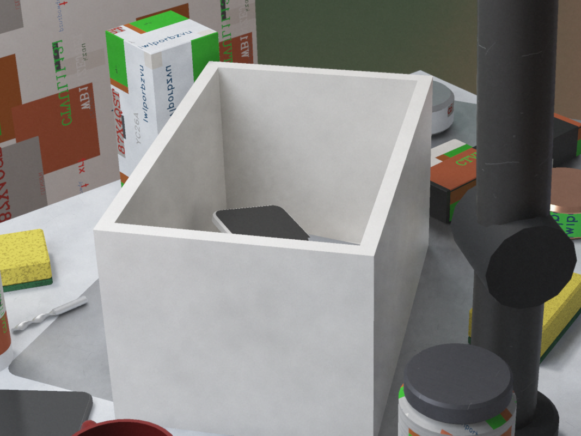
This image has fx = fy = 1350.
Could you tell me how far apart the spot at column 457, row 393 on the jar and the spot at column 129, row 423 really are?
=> 8.6 inches
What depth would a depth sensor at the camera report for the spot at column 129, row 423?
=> 35 inches
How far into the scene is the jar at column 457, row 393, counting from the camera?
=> 33 inches
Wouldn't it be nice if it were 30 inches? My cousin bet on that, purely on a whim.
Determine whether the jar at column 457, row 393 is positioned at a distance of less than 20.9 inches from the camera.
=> no
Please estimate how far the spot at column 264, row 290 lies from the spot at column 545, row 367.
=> 10.6 inches
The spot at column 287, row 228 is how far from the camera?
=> 44.9 inches
